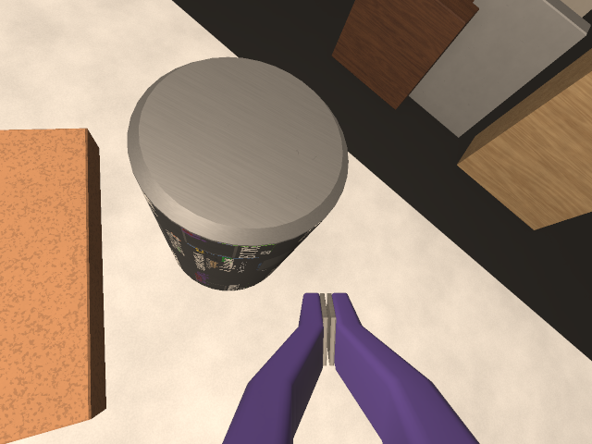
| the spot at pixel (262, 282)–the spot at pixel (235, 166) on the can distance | 4.5 inches |
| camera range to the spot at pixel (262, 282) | 7.5 inches |
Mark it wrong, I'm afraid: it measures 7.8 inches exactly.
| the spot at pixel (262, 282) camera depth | 7.8 inches |
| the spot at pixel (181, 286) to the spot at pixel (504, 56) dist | 62.3 inches |
